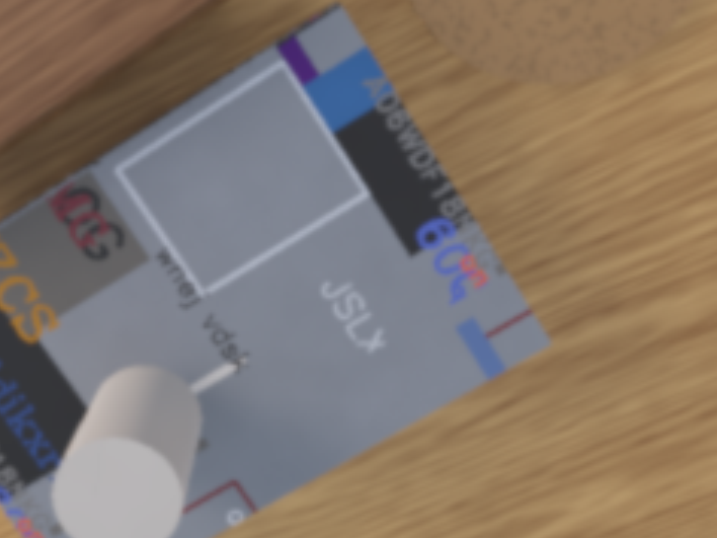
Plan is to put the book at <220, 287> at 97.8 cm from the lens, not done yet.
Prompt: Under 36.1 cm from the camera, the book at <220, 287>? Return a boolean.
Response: true

